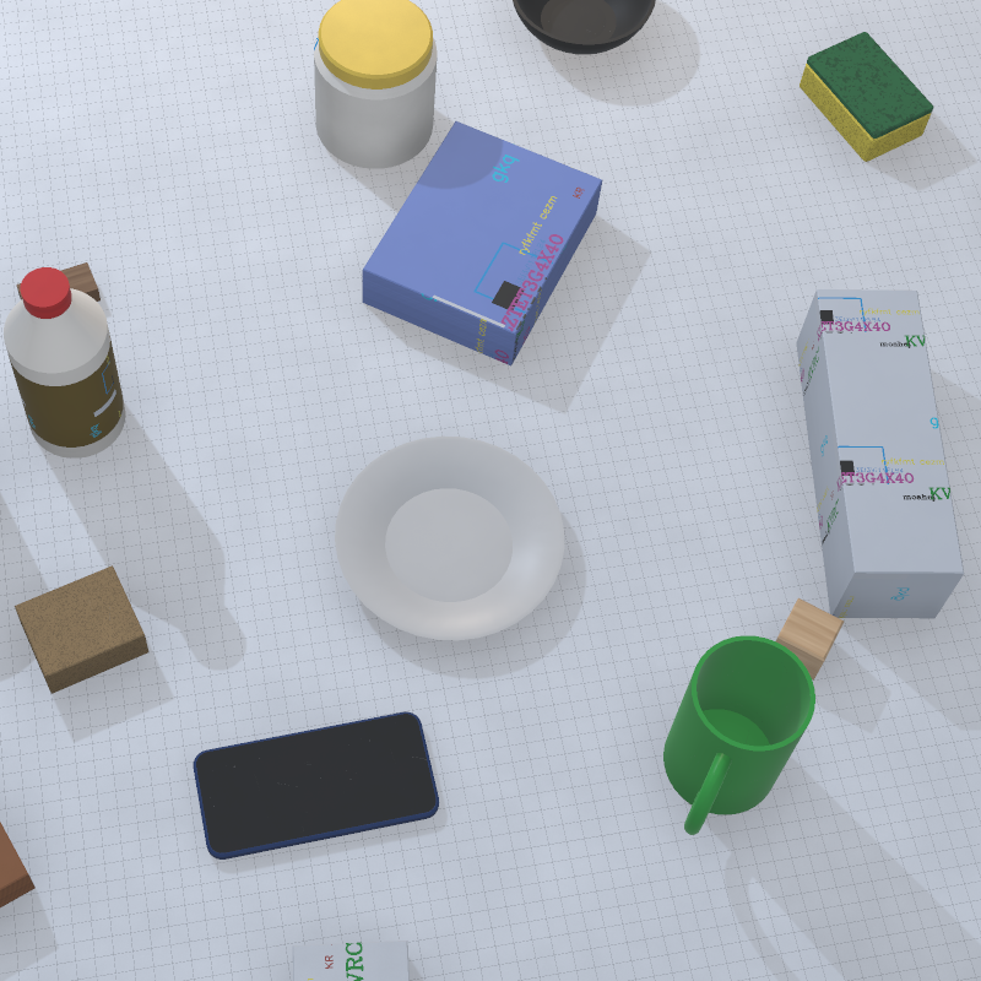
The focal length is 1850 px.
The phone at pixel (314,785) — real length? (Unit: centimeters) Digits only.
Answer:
14.5
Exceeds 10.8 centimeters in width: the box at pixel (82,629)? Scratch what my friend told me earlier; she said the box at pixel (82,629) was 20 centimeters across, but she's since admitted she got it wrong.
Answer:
no
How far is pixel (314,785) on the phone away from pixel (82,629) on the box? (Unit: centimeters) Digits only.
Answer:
17.7
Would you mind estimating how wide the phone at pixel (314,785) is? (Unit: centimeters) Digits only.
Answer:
6.9
